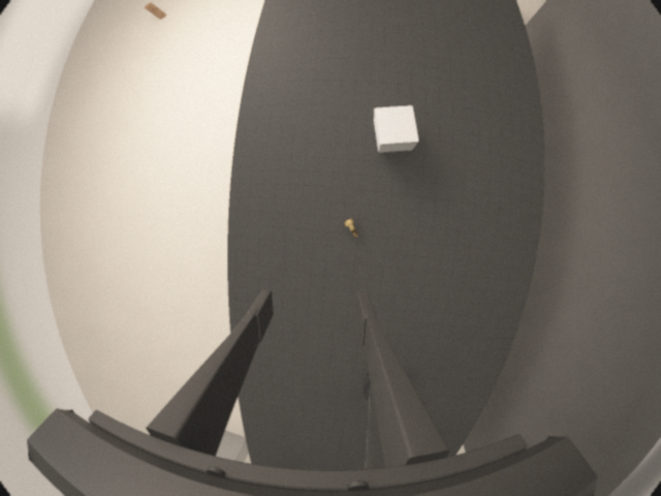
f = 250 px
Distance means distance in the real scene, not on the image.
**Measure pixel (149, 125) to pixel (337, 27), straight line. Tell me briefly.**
~1734 millimeters

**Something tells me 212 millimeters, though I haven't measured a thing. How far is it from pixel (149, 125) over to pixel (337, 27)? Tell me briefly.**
approx 1734 millimeters

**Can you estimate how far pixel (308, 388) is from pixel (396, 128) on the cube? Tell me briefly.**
Around 487 millimeters, point to point.

